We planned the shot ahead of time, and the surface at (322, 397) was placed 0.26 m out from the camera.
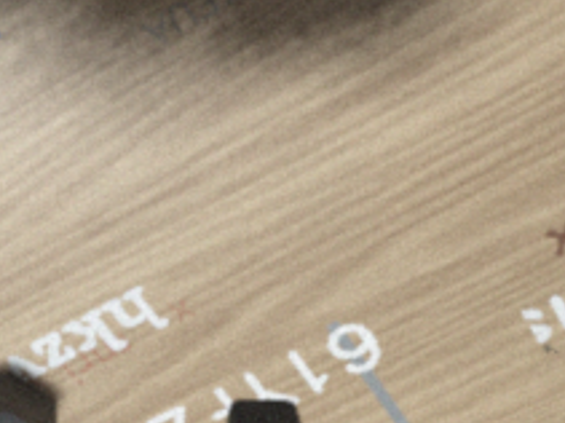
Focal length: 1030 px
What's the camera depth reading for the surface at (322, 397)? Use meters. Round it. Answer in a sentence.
It's 0.26 m away.
